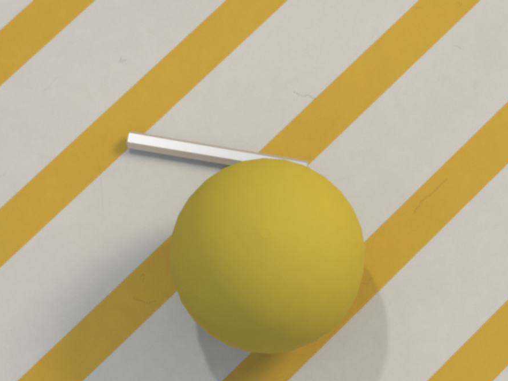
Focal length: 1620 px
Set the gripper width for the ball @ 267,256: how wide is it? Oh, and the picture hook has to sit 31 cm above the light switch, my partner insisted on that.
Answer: 4.5 cm
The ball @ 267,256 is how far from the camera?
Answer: 36.2 cm
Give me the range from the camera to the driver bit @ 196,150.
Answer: 41.2 cm
